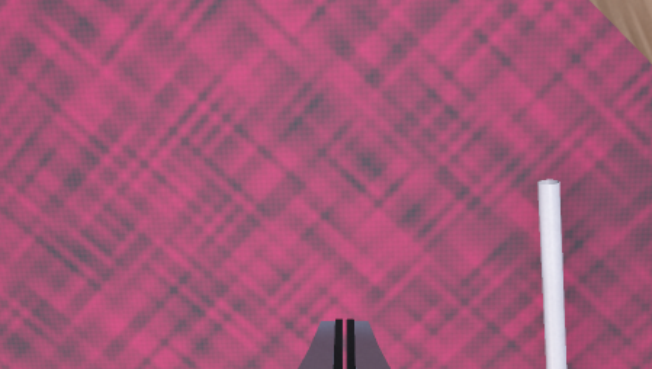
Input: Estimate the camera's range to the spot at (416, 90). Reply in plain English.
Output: The spot at (416, 90) has a depth from the camera of 132 mm.
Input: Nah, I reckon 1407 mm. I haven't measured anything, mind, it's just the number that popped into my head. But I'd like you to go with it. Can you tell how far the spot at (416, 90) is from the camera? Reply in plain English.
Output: The camera sees the spot at (416, 90) at a depth of 132 mm.
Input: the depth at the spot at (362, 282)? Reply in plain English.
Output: The range from the camera to the spot at (362, 282) is 143 mm.
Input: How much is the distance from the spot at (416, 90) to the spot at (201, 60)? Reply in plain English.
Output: From the spot at (416, 90) to the spot at (201, 60) it is 46 mm.
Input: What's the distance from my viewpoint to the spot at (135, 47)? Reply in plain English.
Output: The camera sees the spot at (135, 47) at a depth of 133 mm.
